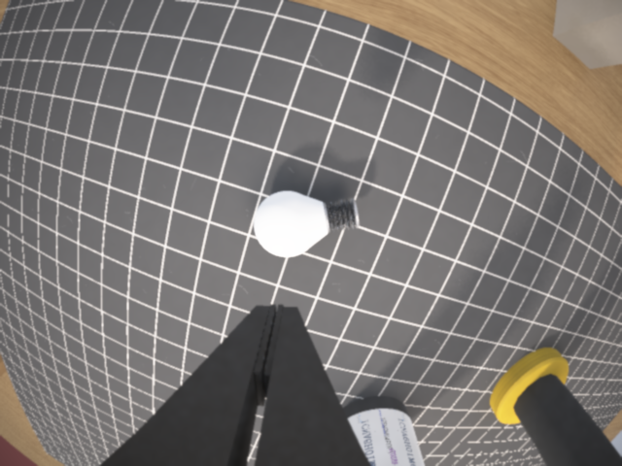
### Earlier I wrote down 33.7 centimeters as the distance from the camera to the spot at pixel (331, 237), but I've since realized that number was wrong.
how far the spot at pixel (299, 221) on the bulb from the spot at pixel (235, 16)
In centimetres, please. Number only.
13.2

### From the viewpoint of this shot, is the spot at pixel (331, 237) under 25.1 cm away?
yes

